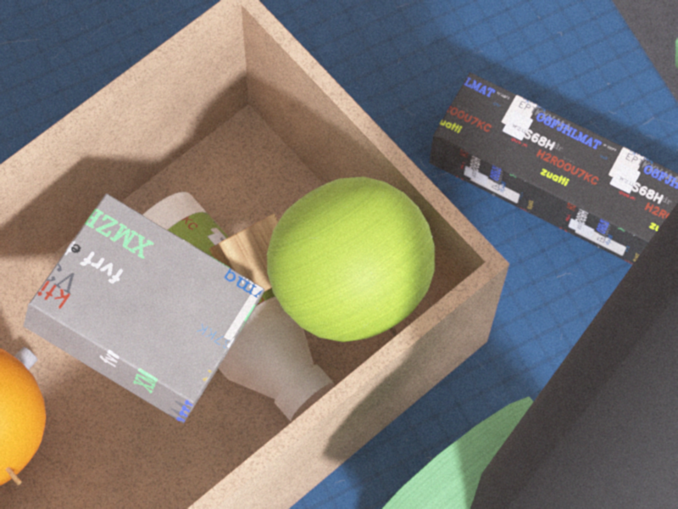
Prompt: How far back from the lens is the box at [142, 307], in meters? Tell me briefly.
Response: 0.866 m from the camera.

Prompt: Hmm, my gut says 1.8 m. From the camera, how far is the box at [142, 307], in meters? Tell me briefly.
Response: Estimated at 0.866 m.

